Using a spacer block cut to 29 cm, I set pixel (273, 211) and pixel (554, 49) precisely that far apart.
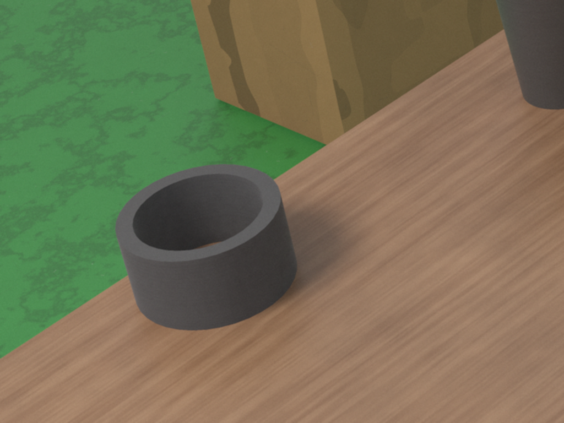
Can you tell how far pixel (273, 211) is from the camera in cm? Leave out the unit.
154.2
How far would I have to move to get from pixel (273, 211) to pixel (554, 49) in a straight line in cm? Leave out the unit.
29
